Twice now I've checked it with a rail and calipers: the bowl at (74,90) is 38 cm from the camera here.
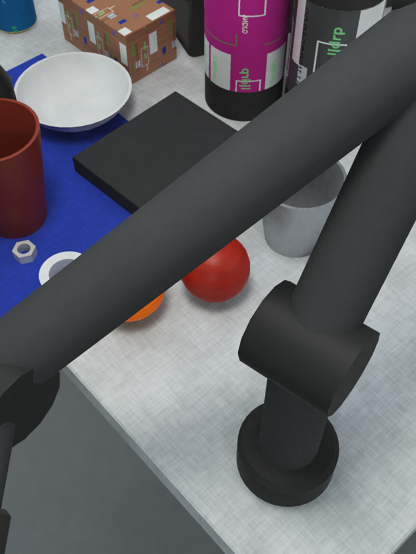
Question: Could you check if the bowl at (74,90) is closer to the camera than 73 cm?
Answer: yes

